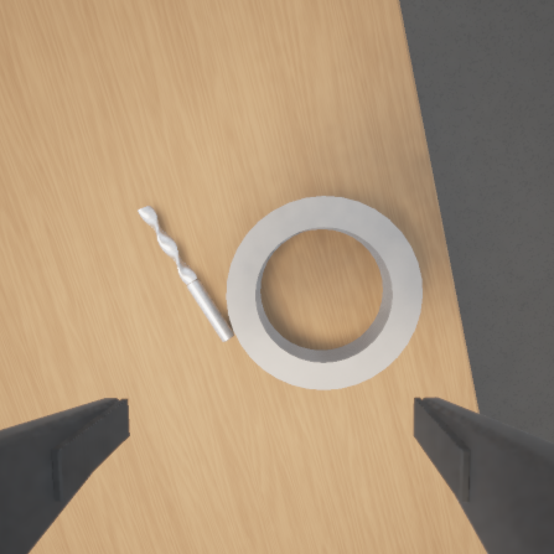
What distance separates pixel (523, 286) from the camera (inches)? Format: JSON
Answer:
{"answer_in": 36.7}
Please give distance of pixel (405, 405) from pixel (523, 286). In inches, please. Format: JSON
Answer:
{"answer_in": 37.1}
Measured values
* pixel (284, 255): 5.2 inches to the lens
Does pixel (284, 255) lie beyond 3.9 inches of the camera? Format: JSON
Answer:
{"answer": true}
